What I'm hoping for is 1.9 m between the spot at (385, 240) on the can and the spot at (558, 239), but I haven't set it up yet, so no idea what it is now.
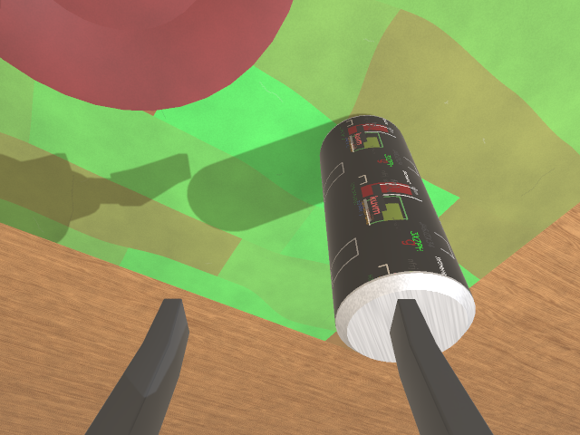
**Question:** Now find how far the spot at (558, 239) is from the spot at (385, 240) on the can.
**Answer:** 1.57 m.

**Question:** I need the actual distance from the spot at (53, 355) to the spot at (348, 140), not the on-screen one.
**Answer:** 2.14 m.

